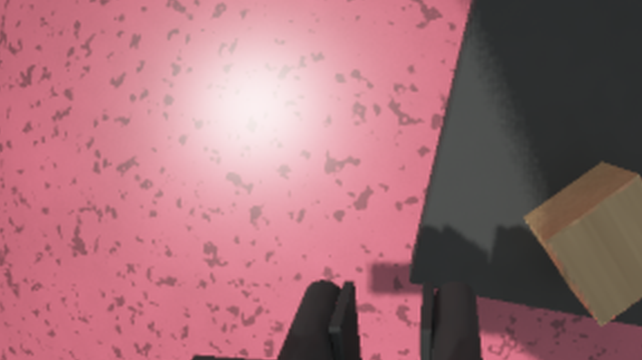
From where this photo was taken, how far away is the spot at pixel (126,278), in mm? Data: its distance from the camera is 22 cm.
220 millimetres
